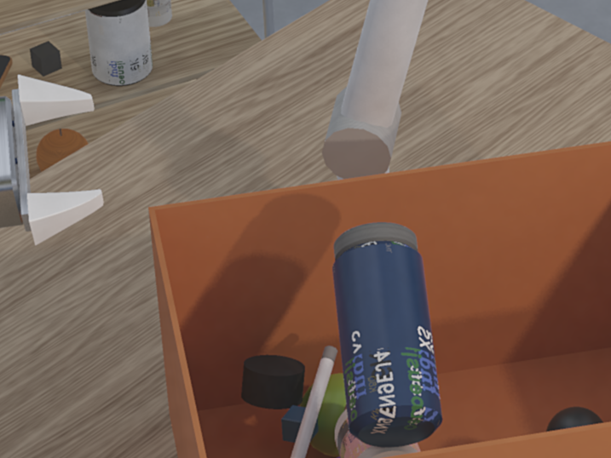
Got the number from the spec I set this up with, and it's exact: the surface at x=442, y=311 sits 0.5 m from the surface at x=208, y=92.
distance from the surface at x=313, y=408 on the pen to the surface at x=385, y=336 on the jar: 0.2 m
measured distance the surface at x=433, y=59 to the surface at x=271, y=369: 0.6 m
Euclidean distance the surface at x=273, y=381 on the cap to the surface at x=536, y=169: 0.3 m
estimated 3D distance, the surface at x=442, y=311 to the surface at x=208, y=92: 0.5 m
